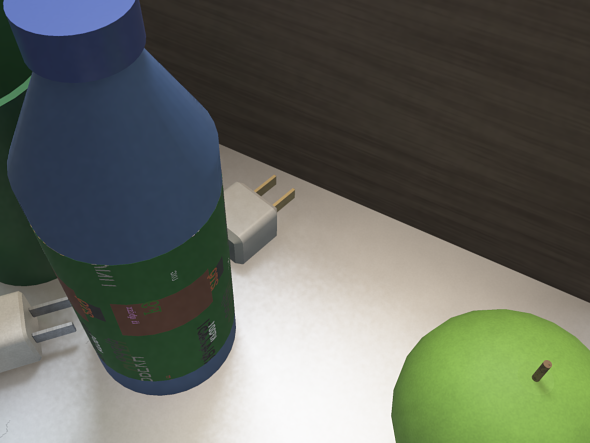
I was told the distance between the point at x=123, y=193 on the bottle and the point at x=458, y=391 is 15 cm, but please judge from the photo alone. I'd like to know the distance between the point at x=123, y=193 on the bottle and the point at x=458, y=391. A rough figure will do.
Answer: 12 cm.
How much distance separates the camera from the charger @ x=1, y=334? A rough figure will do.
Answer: 24 cm.
